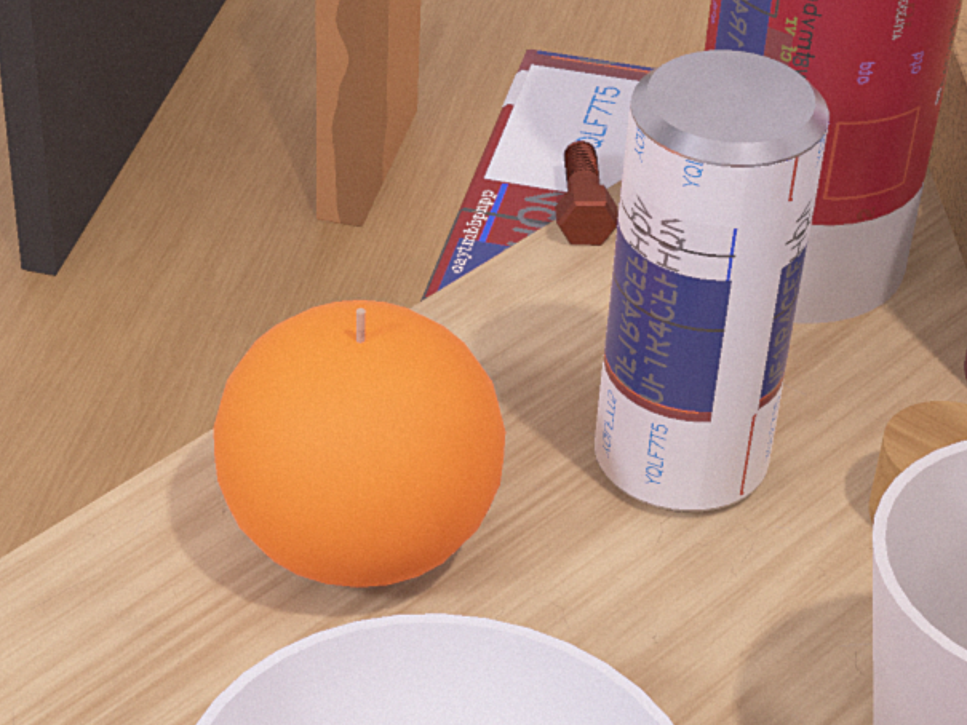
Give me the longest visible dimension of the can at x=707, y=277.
around 5.5 in
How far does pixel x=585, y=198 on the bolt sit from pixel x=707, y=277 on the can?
around 6.2 in
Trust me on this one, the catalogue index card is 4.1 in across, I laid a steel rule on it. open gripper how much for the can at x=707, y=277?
around 2 in
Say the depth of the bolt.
around 30.9 in
